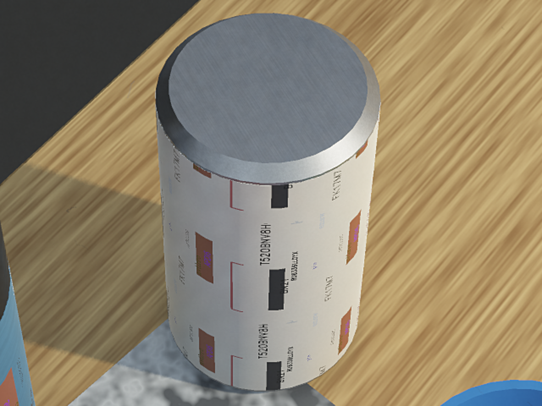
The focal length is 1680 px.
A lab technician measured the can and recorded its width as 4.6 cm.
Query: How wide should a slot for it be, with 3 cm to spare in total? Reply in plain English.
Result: That comes to 7.6 cm.
